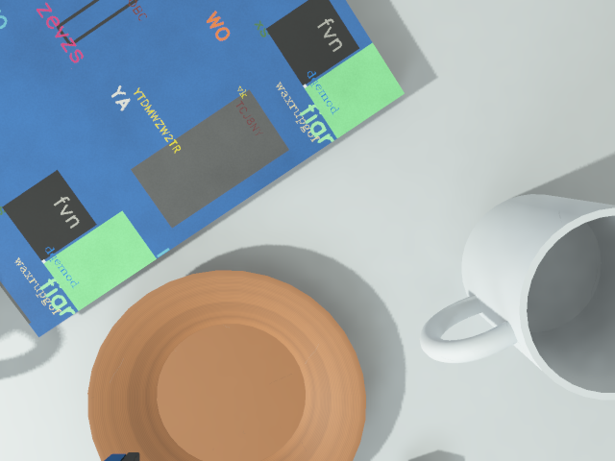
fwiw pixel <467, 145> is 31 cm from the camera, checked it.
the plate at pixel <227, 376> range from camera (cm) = 32
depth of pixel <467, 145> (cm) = 31
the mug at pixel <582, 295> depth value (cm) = 31
